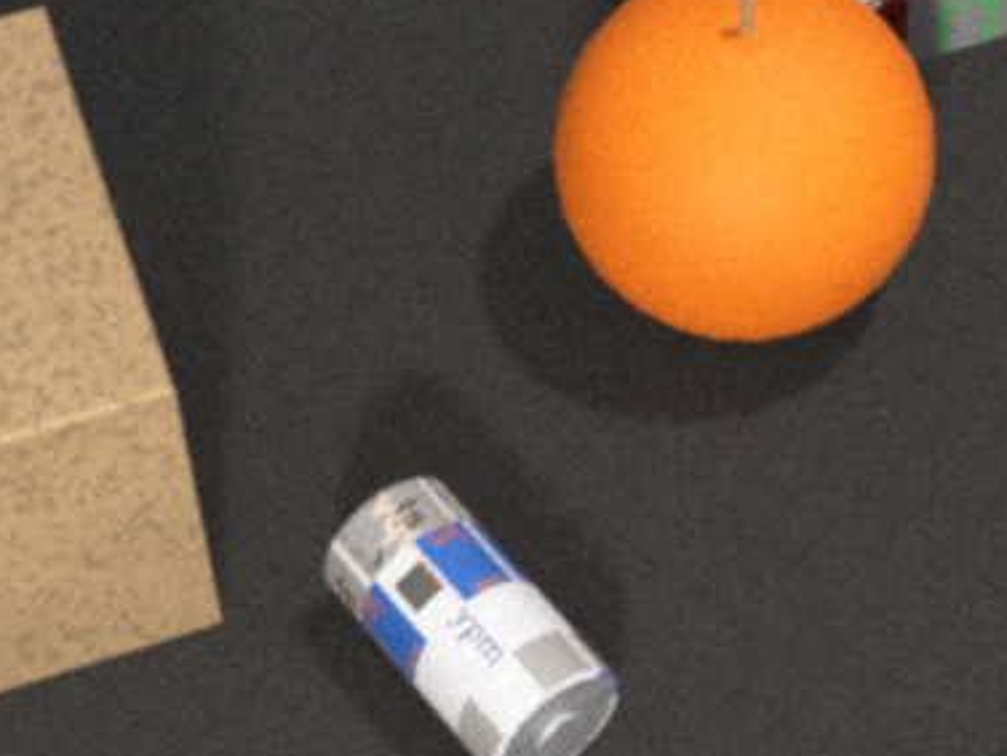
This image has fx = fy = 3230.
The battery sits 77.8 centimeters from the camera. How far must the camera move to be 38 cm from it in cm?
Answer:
39.8 cm
